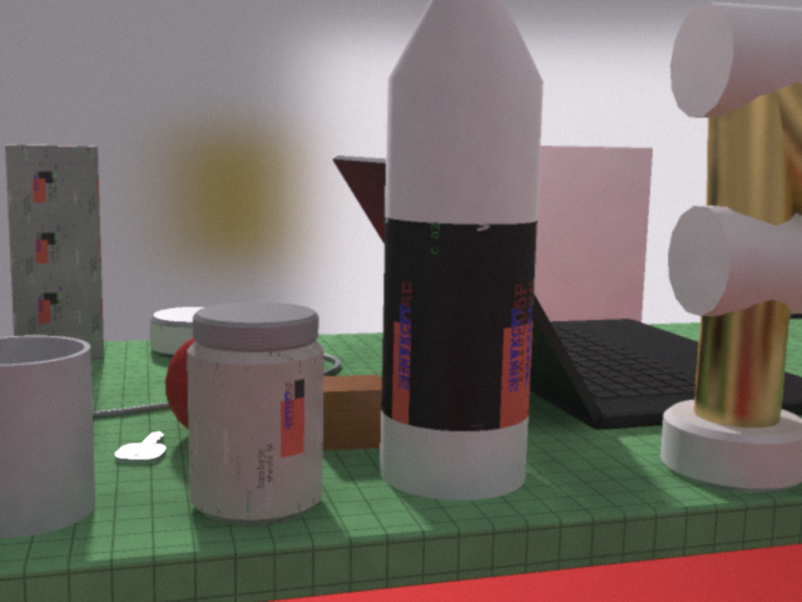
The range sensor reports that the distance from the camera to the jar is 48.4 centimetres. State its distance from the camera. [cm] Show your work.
Distance from the camera ≈ 48.4 cm (from the question)
No estimate is needed, so the answer is 48.4 cm.
